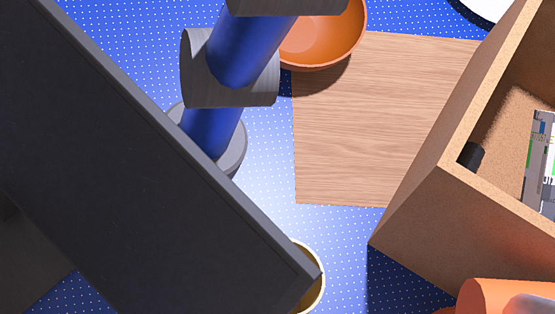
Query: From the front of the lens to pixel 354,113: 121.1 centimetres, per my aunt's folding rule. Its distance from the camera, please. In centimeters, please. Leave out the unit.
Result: 121.1
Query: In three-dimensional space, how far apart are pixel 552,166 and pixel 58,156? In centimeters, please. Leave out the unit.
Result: 51.6
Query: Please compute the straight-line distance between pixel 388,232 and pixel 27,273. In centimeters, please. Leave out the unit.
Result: 37.2
